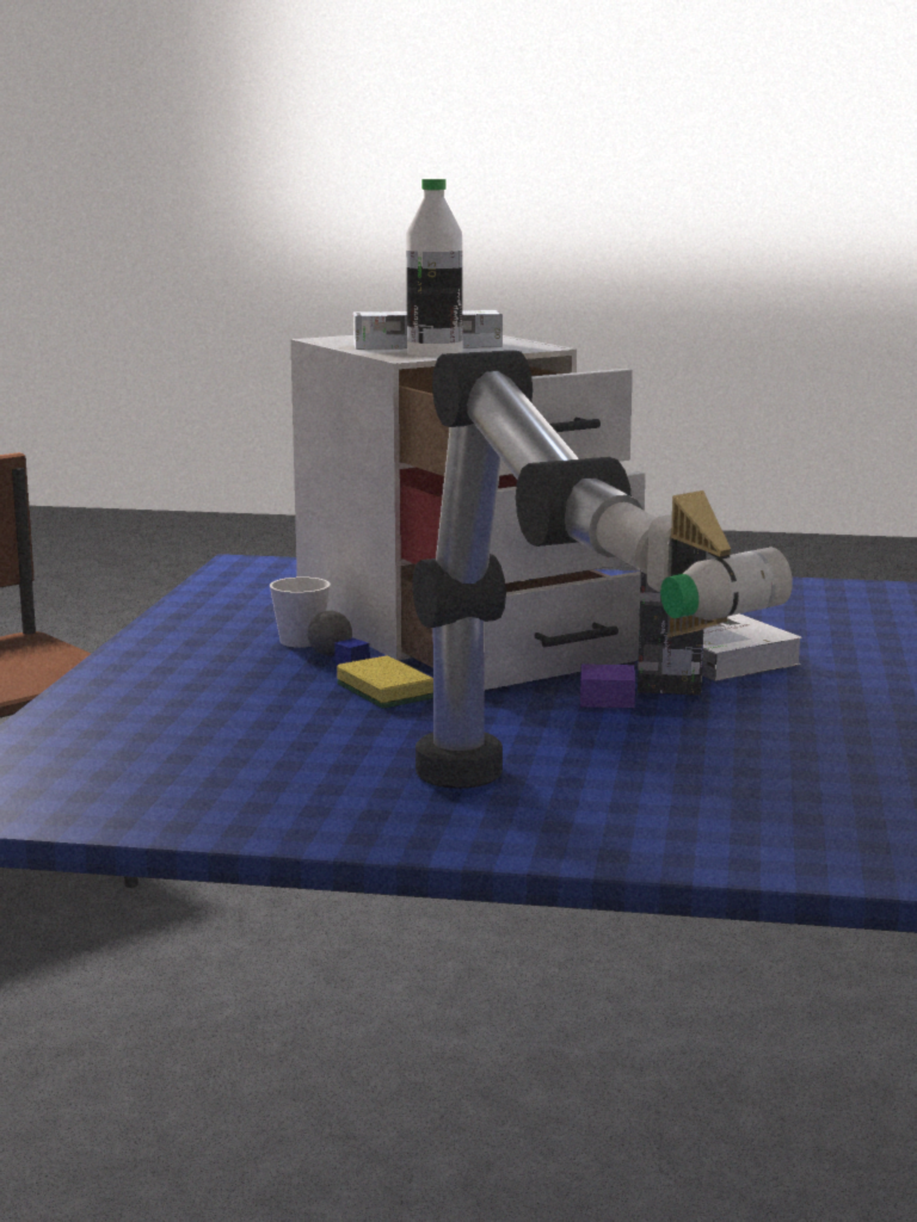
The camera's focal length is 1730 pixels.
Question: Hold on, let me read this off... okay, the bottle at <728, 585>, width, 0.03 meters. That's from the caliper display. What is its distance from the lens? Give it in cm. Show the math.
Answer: Actual size = 3.0 cm (from the question)
Edges: (720, 560), (732, 615)
Size in the image = √((732 - 720)² + (615 - 560)²) = 56 px
Distance from the camera = focal length · actual size / size in the image = 1730 · 3.0 / 56 = 92.7 cm
